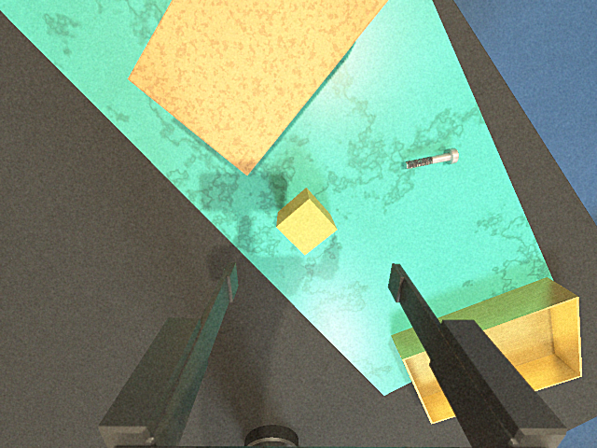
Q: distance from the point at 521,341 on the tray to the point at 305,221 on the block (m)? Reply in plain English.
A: Going straight from the point at 521,341 on the tray to the point at 305,221 on the block covers 0.368 m.
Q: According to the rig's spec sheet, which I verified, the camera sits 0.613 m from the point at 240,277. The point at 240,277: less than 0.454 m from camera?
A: no
